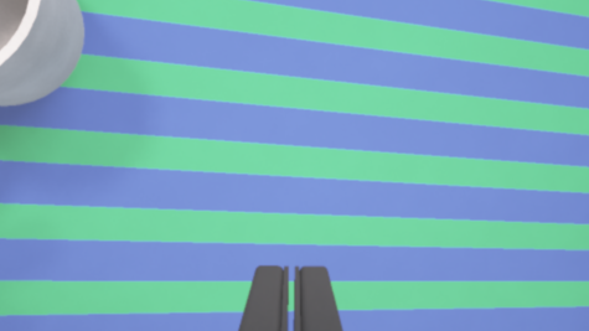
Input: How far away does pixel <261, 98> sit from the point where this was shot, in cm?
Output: 26.9cm.
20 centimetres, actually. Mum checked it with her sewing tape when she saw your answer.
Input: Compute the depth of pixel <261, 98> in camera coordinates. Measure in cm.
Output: The depth is 20cm.
